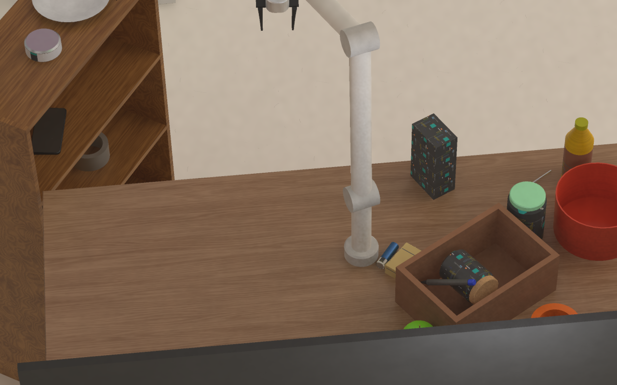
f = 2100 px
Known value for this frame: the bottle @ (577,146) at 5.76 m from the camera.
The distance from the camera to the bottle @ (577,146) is 5.76 m.
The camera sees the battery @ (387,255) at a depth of 5.69 m.
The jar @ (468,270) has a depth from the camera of 5.48 m.
